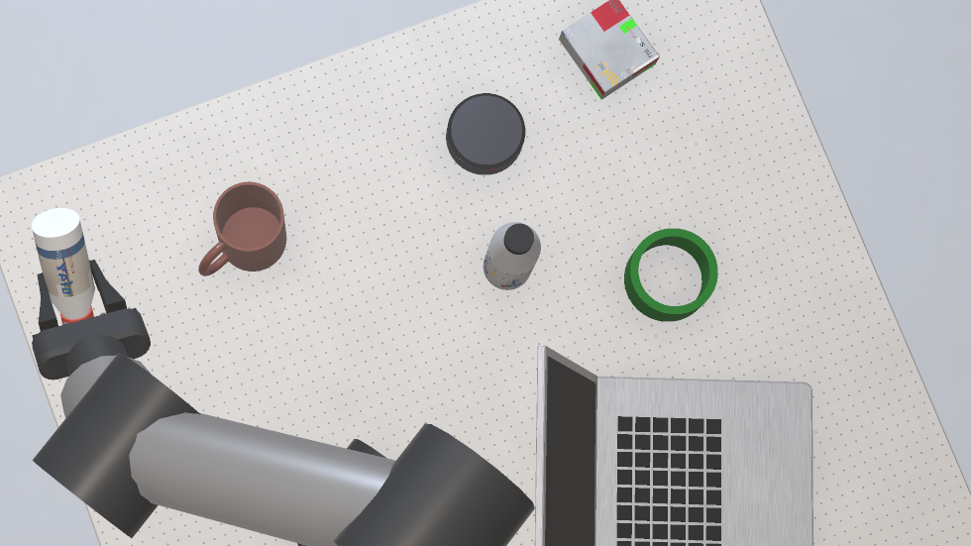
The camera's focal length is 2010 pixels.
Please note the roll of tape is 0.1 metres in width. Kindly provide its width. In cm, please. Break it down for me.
Real span ≈ 10.0 cm (your figure)
There's nothing to calculate: the width is 10.0 cm.
